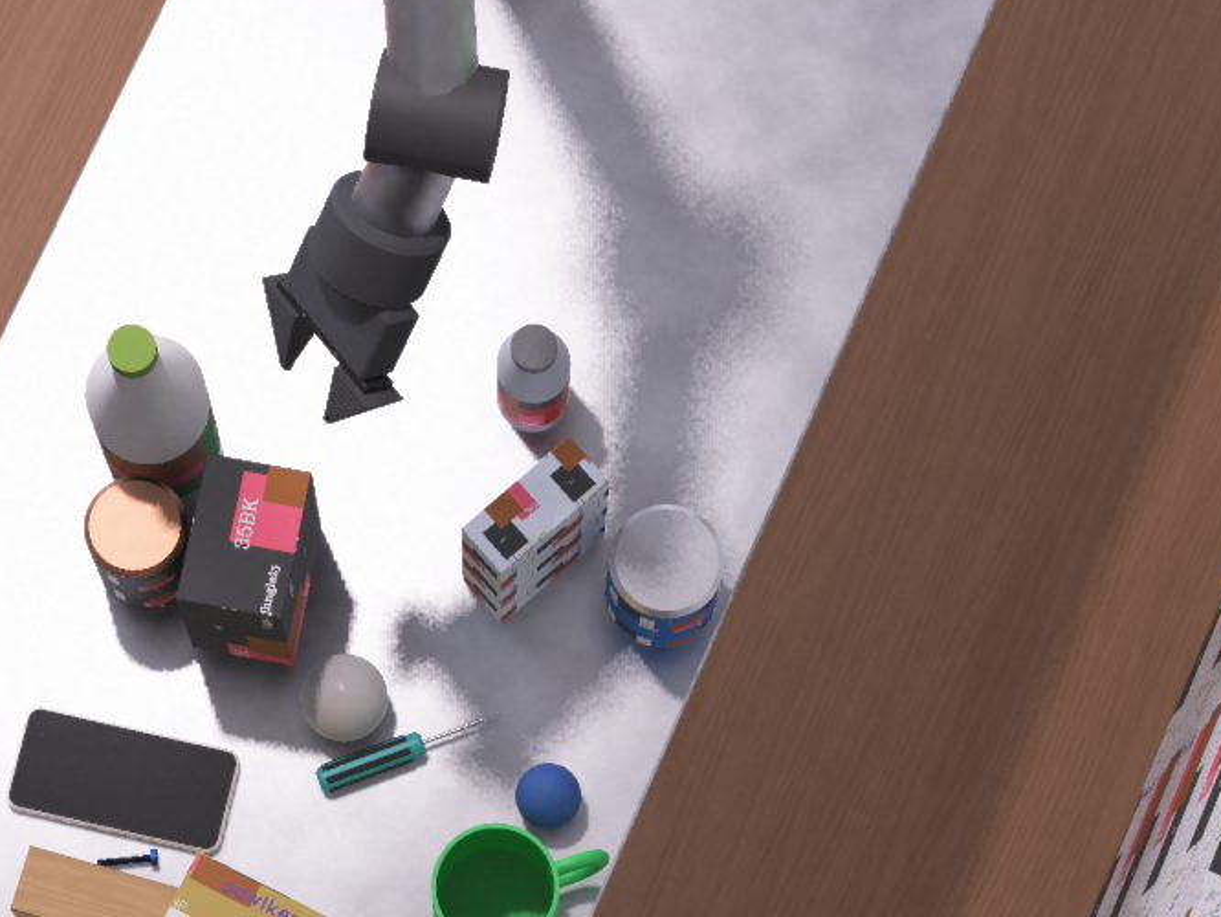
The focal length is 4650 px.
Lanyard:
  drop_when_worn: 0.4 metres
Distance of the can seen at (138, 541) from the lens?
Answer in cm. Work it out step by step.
Actual span ≈ 6.3 cm
Edges: (87, 542), (186, 542)
Span in the image = 186 − 87 = 99 px
Depth = focal length × actual span / span in the image = 4650 × 6.3 / 99 = 295.9 cm
